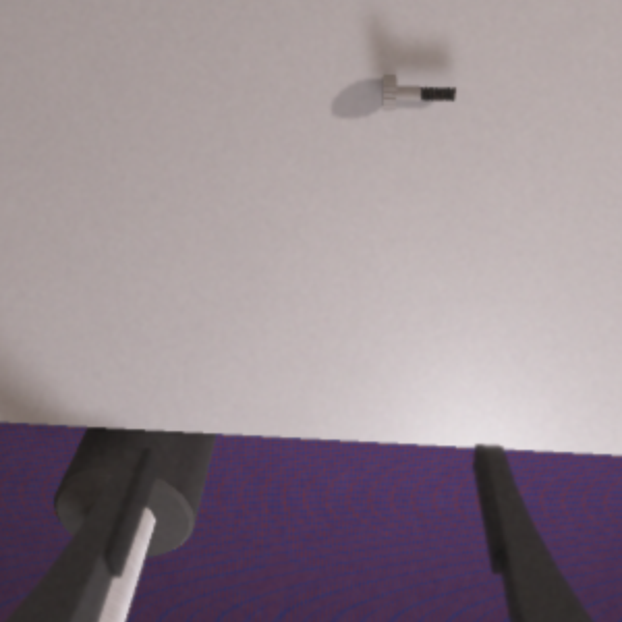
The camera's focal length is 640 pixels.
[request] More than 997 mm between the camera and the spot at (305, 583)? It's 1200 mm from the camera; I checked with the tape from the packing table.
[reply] Yes
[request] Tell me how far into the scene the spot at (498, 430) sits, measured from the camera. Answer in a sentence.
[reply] That's 280 mm.
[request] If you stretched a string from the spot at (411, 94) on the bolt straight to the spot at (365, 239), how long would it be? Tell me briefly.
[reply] 54 mm
